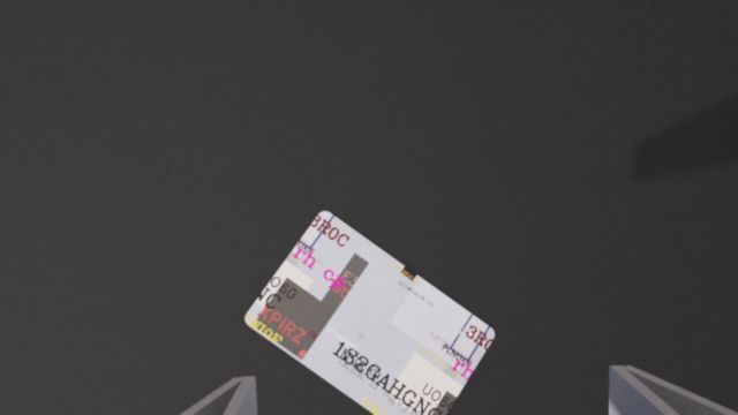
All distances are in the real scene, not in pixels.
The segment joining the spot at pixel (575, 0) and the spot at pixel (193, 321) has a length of 8.4 inches.
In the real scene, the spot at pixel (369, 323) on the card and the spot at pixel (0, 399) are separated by 5.4 inches, point to point.
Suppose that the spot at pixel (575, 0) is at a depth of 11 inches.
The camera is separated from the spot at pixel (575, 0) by 11 inches.
